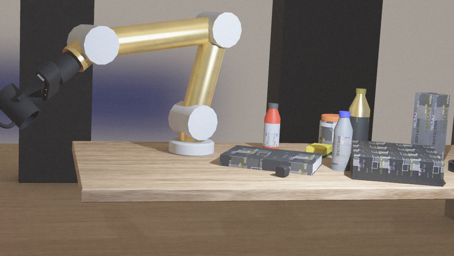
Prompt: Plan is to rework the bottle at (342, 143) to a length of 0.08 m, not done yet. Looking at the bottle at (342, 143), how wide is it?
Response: About 0.05 m.

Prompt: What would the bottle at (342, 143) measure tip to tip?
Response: About 0.16 m.

